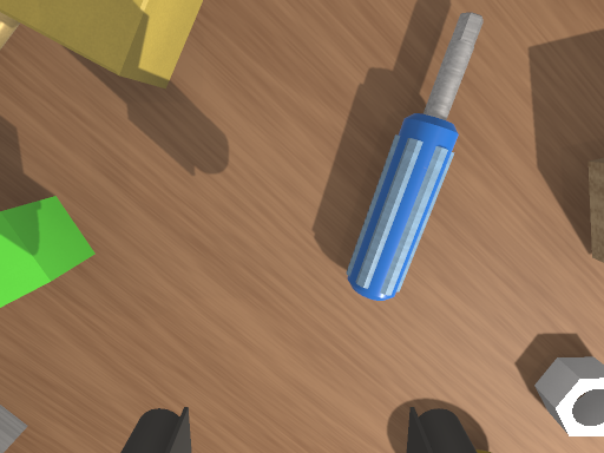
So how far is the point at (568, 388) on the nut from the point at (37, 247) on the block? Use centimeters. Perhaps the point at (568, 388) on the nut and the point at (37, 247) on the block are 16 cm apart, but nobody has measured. Roughly 23.9 cm
